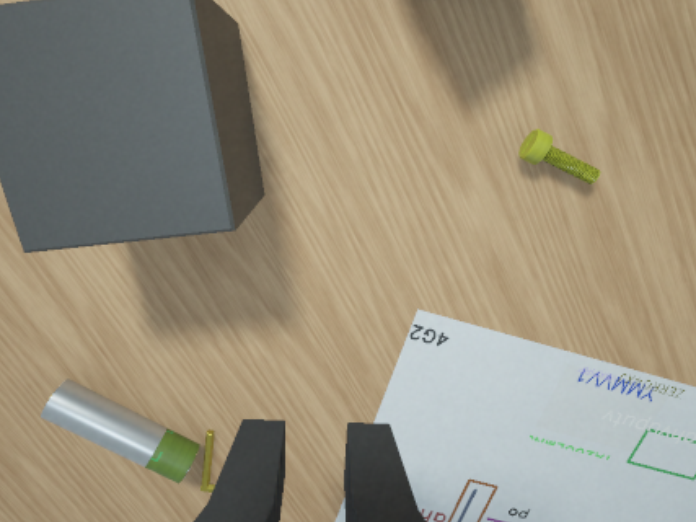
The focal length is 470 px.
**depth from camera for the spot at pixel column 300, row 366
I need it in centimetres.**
20.4

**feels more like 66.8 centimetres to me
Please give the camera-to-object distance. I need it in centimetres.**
20.4

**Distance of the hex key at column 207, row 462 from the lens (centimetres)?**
21.4

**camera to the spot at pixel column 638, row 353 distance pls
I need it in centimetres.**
20.7

